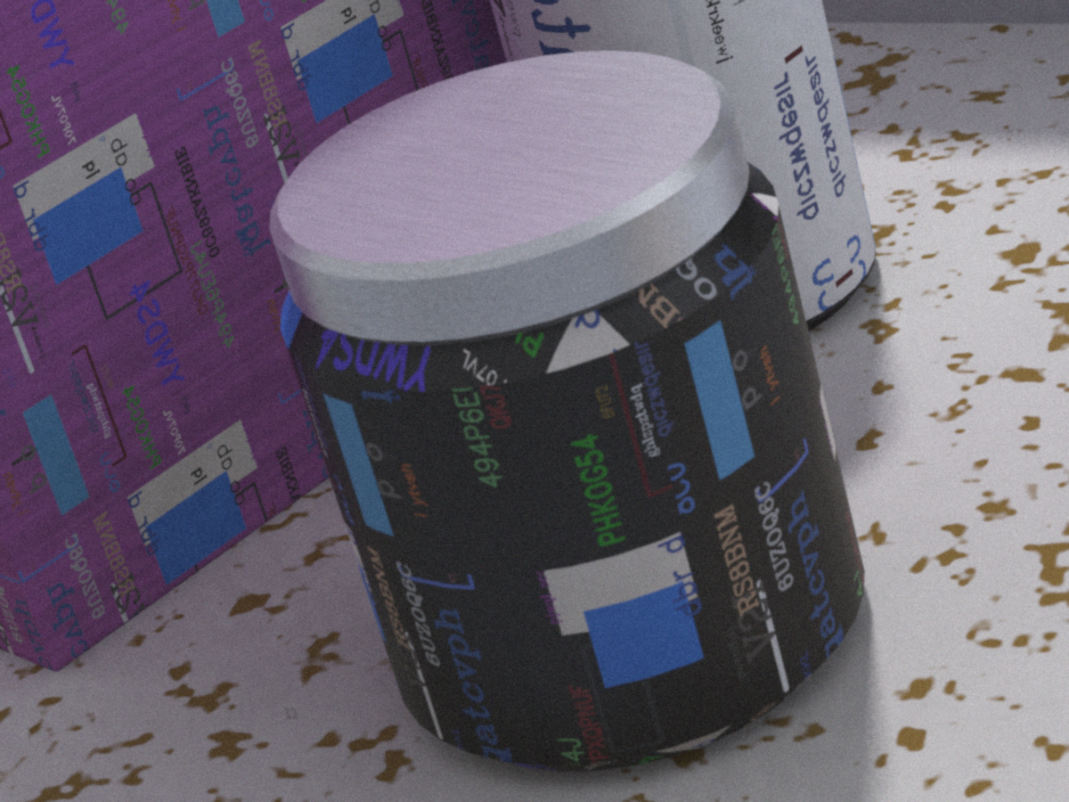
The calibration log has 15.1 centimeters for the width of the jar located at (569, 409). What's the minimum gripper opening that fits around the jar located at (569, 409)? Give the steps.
Real size = 15.1 cm (as stated)
No estimate is needed, so the answer is 15.1 cm.
